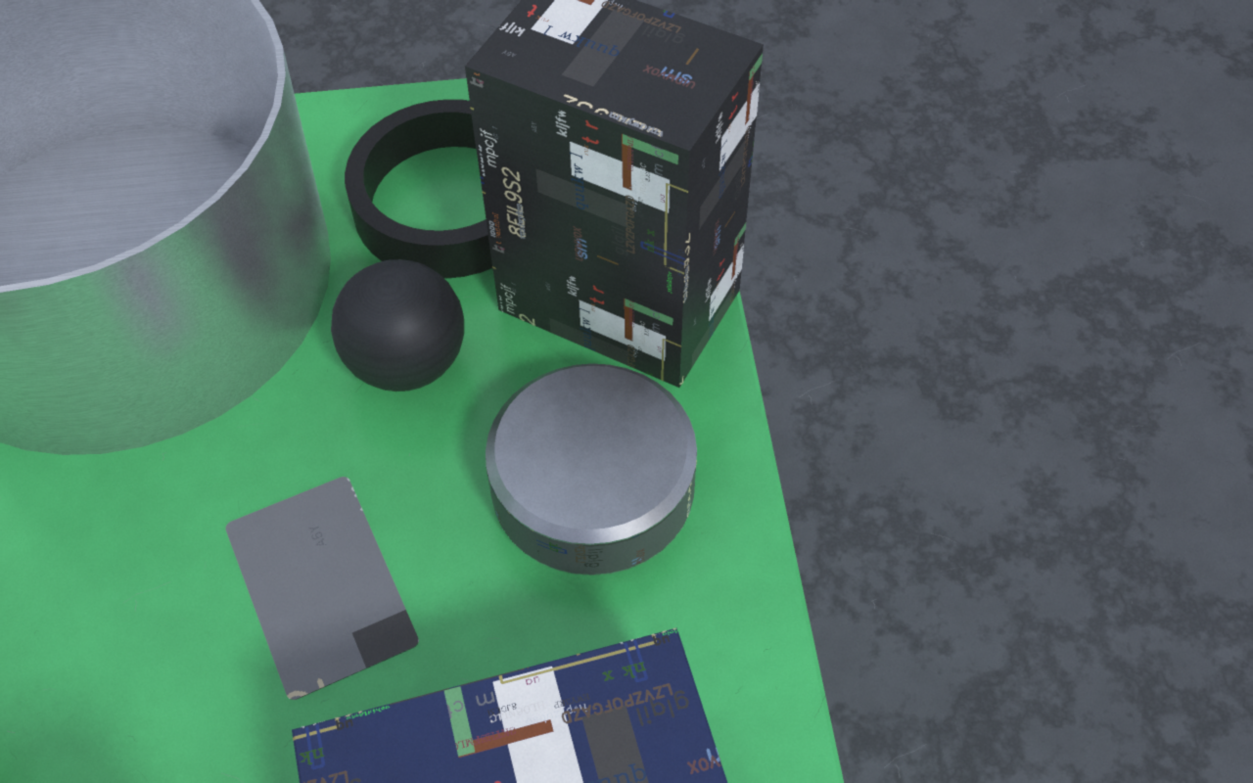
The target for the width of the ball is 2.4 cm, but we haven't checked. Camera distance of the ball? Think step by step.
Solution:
Actual size ≈ 5.5 cm
Edges: (331, 325), (464, 325)
Size in pixels = 464 - 331 = 133 px
Focal length ≈ 1370 px
Depth = focal length · actual size / size in pixels = 1370 · 5.5 / 133 = 56.7 cm
